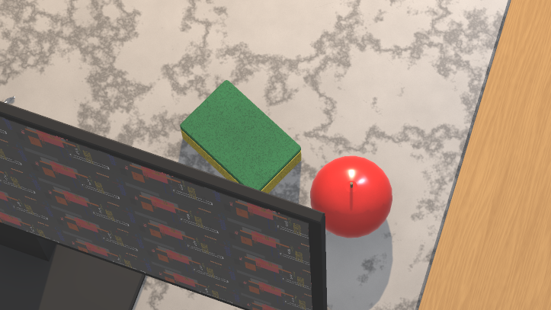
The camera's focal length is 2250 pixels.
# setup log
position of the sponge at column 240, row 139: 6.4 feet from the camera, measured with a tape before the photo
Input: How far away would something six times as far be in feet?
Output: 38.4 feet.
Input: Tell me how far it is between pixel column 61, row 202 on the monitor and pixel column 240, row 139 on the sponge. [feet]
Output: 1 foot.
